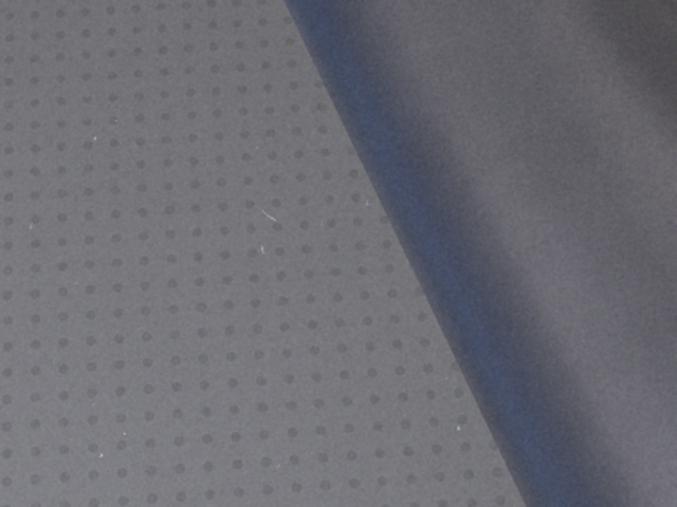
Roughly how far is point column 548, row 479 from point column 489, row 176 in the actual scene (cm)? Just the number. 4.7
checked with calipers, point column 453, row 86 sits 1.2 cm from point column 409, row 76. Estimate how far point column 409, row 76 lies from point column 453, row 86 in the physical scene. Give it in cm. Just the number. 1.2
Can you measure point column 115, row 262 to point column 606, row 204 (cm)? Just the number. 49.5
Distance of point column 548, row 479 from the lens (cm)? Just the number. 22.1
